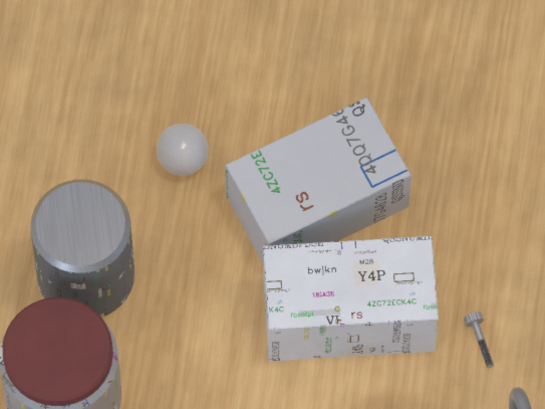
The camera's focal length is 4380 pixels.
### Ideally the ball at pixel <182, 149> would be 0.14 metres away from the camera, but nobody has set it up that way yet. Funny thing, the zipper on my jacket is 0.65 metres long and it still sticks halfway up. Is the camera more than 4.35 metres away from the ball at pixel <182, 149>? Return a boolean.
false

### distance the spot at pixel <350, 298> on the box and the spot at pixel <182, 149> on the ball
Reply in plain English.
Roughly 0.19 metres.

